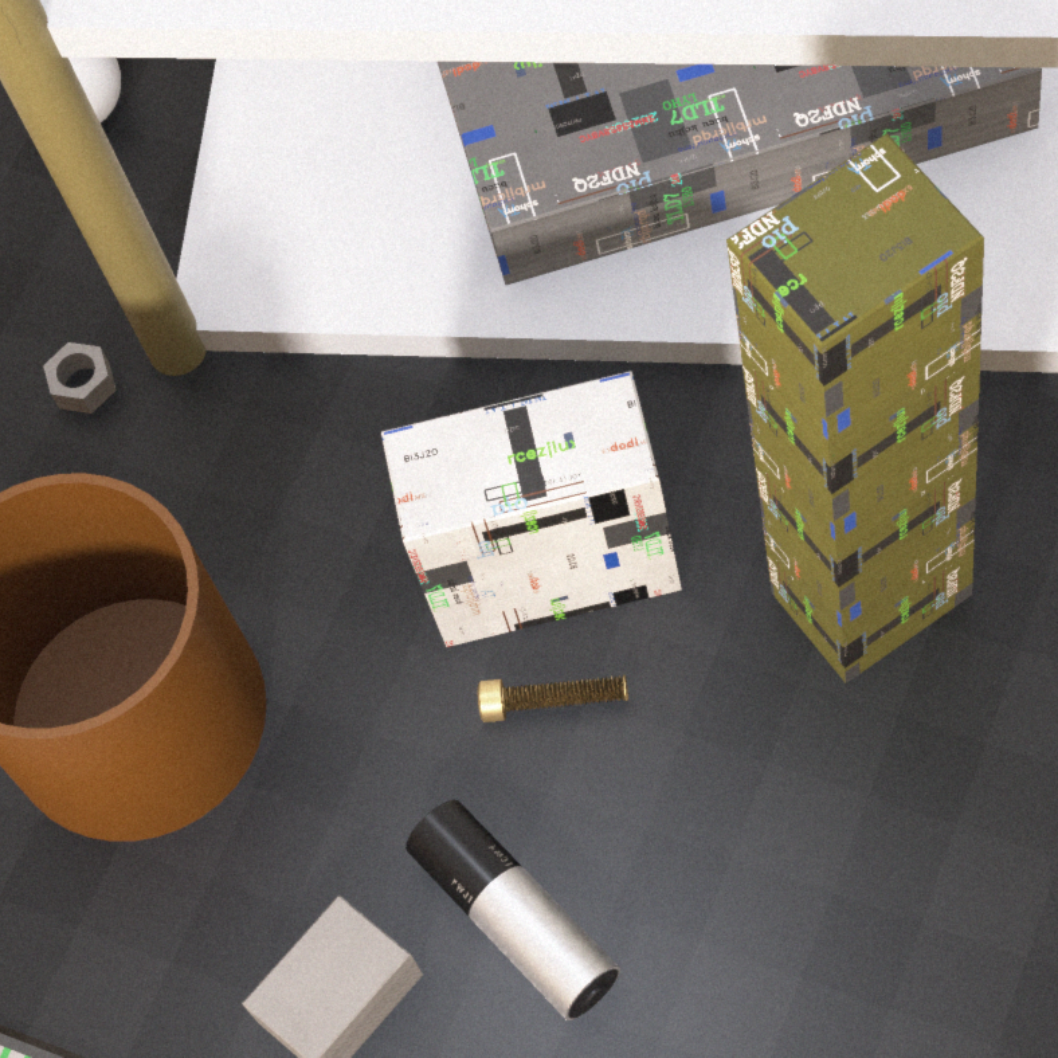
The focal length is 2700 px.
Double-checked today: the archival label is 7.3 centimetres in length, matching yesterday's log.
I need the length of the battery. 7.3 centimetres
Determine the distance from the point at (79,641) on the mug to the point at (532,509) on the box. 16.6 centimetres
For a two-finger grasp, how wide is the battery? 2 centimetres
